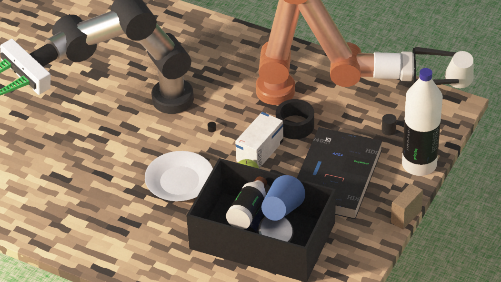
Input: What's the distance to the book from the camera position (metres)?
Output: 3.79 m
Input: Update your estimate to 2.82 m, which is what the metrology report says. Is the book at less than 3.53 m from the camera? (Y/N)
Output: Y
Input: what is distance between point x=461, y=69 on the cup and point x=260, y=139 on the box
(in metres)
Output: 0.41 m
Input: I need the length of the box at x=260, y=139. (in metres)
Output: 0.1 m
